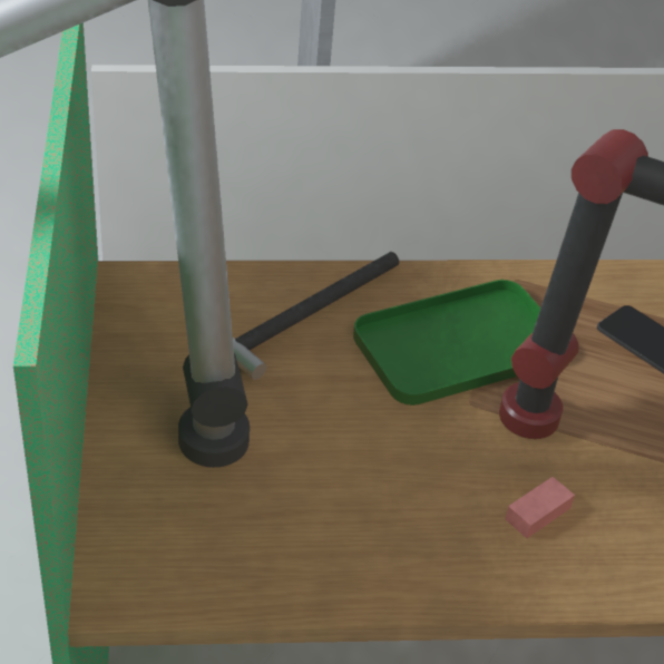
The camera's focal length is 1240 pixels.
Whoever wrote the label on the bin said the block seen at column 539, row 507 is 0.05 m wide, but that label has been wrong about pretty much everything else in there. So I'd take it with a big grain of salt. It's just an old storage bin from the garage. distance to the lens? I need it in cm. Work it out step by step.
Physical size ~ 4.1 cm
Endpoints: (530, 493), (549, 521)
Apparent size = sqrt((549 - 530)**2 + (521 - 493)**2) = 34 px
Depth = focal length * physical size / apparent size = 1240 * 4.1 / 34 = 149.5 cm
